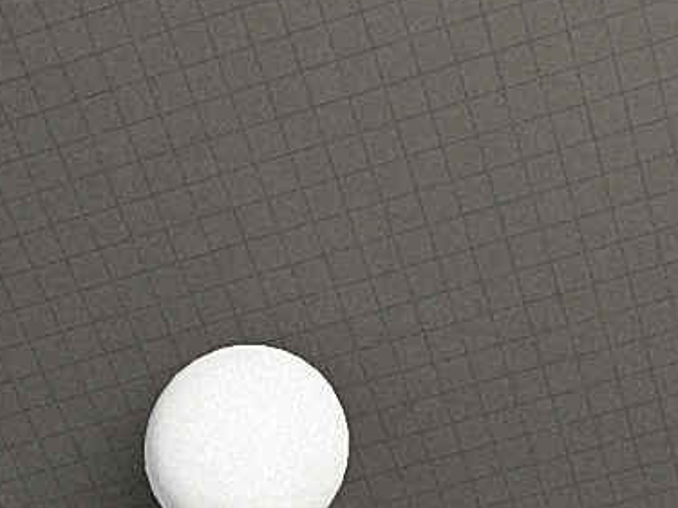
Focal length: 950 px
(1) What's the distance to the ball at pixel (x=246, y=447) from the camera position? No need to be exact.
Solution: 10 inches
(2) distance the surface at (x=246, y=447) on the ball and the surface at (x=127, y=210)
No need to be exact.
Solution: 4 inches
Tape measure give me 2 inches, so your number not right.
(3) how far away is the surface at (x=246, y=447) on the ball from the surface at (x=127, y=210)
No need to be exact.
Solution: 2 inches
